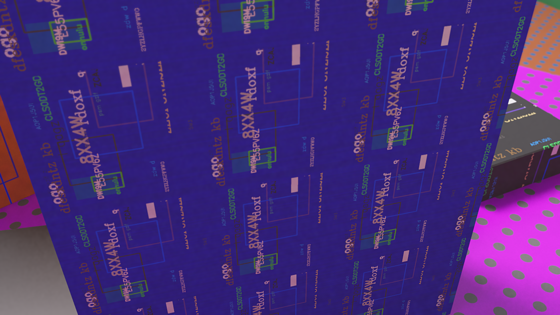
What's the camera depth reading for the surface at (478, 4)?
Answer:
17.4 centimetres.
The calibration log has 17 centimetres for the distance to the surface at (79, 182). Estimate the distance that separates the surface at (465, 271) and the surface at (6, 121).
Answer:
27.5 centimetres.
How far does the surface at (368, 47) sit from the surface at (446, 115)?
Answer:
4.5 centimetres.
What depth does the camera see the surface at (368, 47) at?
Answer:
17 centimetres.
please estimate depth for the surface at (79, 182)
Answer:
17 centimetres.
